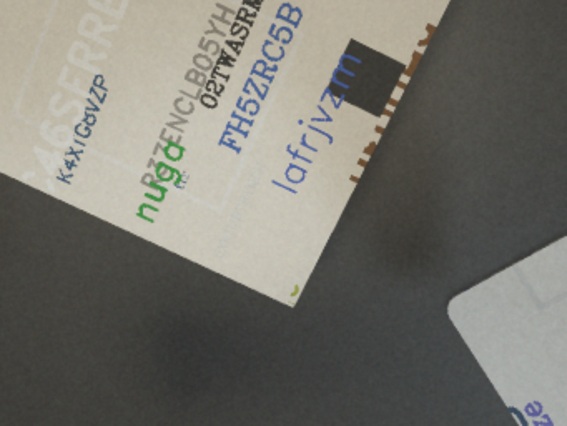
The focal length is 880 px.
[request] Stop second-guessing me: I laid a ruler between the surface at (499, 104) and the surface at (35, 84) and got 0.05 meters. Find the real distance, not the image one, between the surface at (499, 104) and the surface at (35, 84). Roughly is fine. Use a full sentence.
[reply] The distance from the surface at (499, 104) to the surface at (35, 84) is 0.05 meters.
